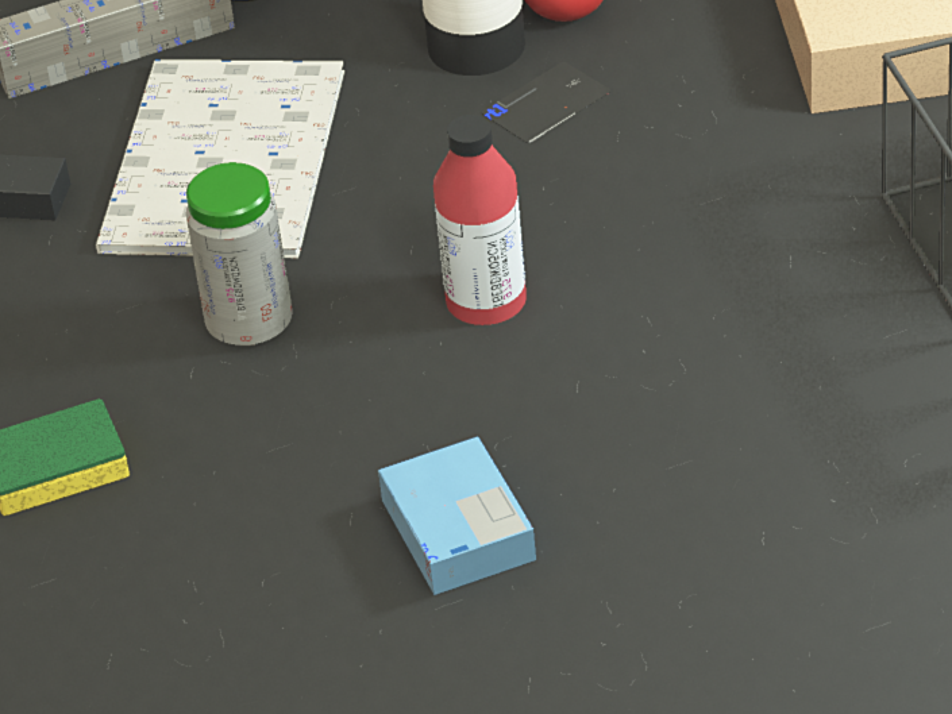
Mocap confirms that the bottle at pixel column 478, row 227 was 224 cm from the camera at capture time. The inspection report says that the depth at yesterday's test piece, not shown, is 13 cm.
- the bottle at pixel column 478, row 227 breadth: 6 cm
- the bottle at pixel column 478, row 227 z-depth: 224 cm
